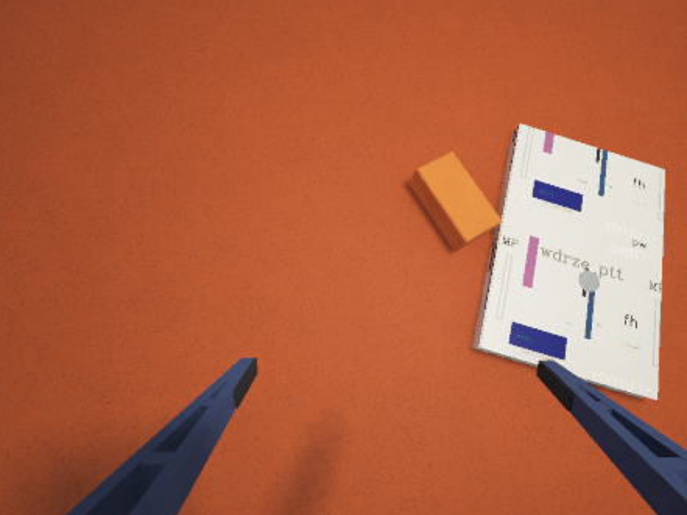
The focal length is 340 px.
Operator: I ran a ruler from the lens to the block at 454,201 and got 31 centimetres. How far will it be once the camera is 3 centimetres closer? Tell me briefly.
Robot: That would be 28 centimetres.
